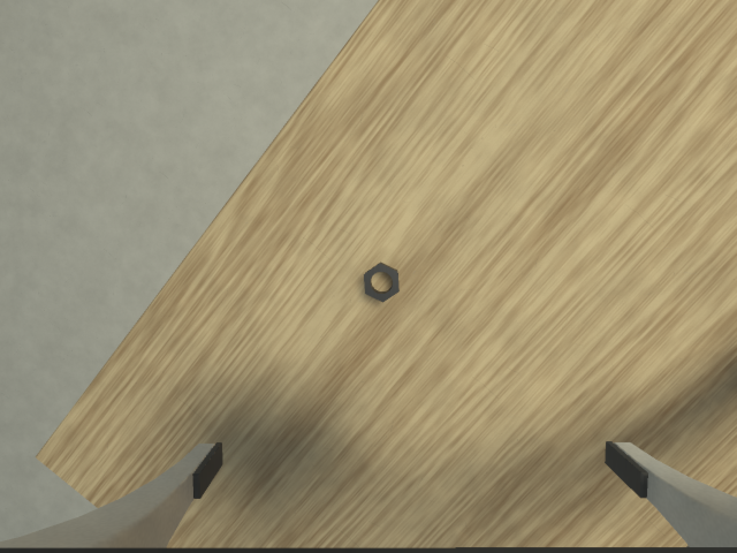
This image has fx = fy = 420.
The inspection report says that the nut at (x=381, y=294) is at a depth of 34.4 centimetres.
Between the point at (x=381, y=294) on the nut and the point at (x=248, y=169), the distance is 79.8 centimetres.
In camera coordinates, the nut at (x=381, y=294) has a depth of 34.4 centimetres.
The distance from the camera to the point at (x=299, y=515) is 38.4 centimetres.
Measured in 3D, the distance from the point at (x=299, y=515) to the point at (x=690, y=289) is 38.3 centimetres.
